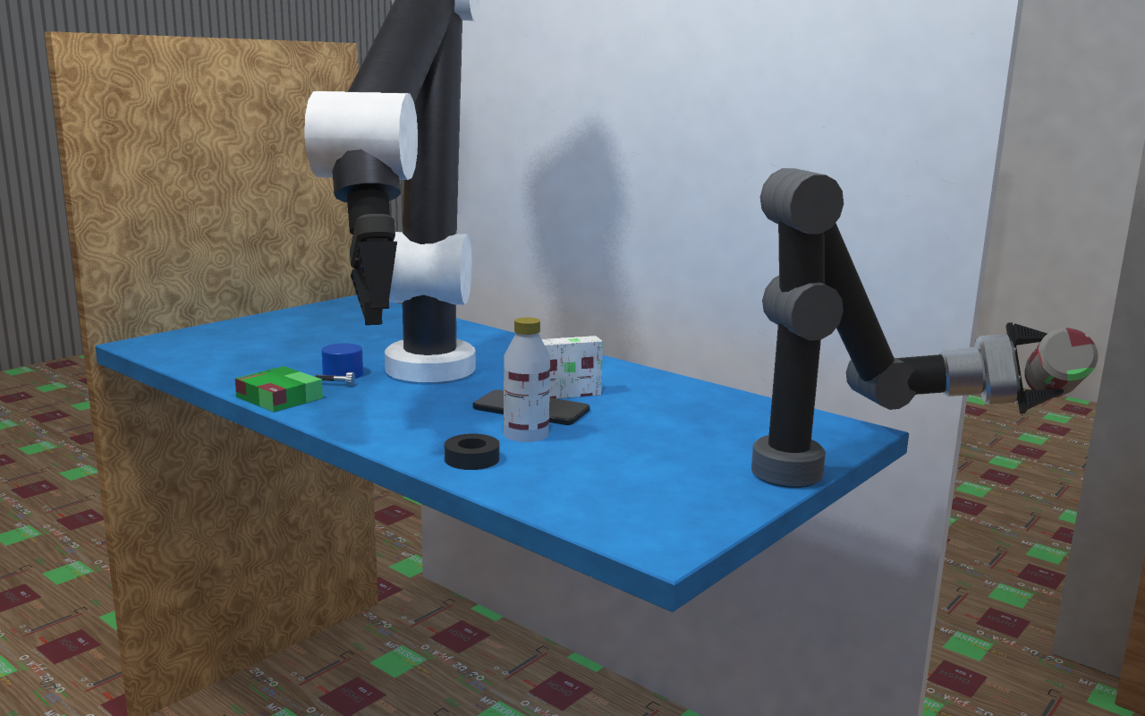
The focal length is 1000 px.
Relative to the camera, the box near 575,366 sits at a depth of 1321 millimetres.
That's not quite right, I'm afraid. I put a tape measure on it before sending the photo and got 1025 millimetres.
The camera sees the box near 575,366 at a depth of 1025 millimetres.
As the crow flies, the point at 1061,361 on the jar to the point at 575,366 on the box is 451 millimetres.
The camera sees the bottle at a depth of 894 millimetres.
